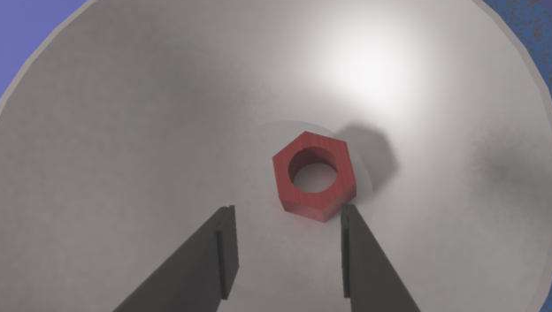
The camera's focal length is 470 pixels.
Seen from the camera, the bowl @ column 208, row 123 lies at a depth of 23 cm.
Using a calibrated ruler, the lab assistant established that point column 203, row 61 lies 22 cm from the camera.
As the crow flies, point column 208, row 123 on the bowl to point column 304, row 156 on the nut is 5 cm.
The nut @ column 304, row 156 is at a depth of 20 cm.
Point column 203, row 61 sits 22 cm from the camera.
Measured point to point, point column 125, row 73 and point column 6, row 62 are 11 cm apart.
